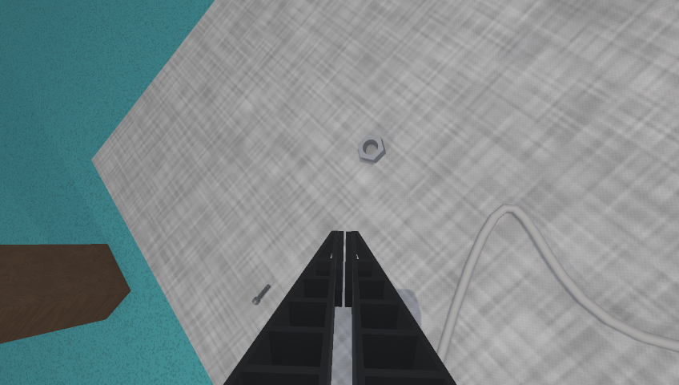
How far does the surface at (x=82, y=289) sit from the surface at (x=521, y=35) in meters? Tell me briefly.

Around 1.89 meters.

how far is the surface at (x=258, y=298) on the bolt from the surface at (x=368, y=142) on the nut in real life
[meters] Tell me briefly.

Just about 0.16 meters.

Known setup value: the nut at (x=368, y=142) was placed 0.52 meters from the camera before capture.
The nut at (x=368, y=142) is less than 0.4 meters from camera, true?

no

